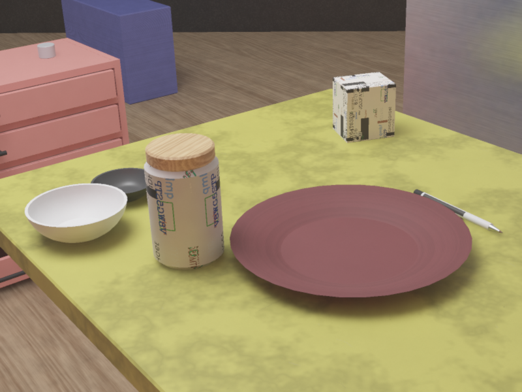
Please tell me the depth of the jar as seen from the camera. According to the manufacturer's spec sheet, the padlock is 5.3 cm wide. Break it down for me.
Physical size ≈ 7.1 cm
Endpoints: (148, 203), (220, 199)
Size in the image = √((220 − 148)² + (203 − 199)²) = 72 px
Focal length ≈ 830 px
Depth = focal length × physical size / size in the image = 830 × 7.1 / 72 = 81.8 cm
